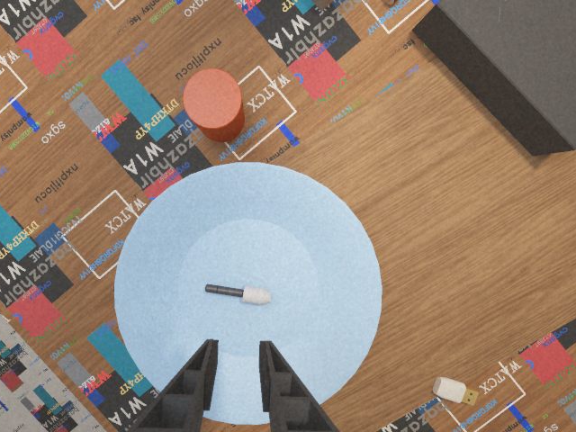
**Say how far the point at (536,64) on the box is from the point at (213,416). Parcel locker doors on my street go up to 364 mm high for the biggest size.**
337 mm

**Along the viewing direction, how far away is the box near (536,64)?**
230 mm

